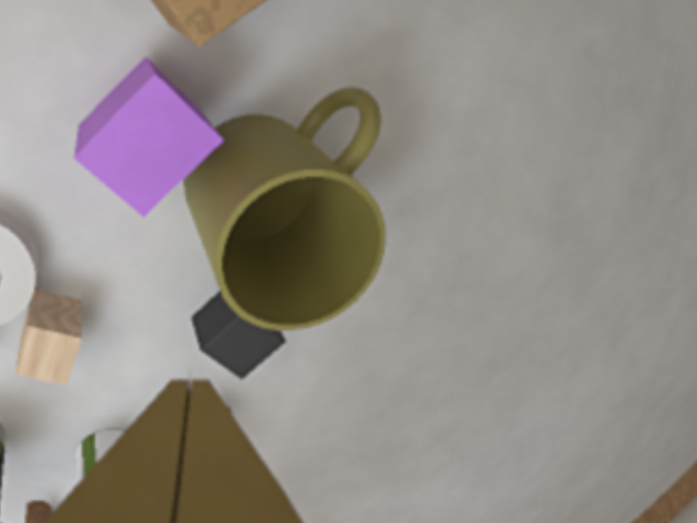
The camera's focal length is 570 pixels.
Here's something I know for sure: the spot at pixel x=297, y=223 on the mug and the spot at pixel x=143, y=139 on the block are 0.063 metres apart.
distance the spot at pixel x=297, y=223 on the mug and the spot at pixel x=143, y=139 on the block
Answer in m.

0.063

